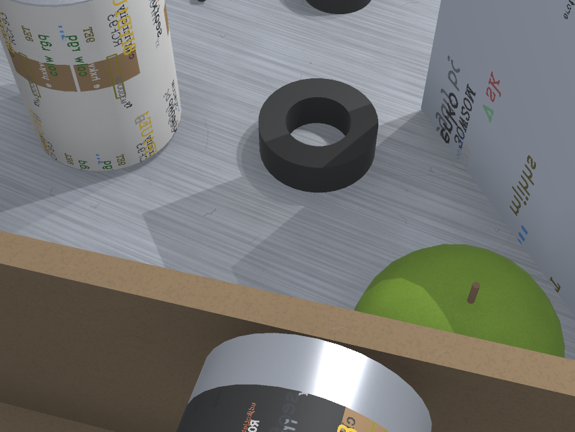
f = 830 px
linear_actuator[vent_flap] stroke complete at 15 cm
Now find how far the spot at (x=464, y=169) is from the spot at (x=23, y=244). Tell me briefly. They're about 23.7 cm apart.
